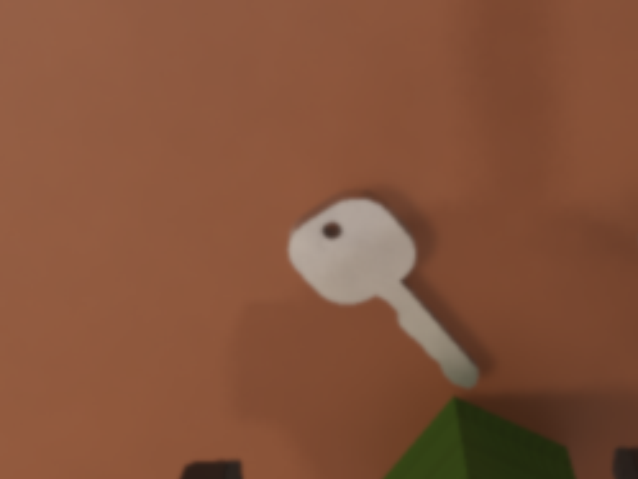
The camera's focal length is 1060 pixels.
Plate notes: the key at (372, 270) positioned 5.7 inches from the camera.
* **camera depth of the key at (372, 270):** 5.7 inches
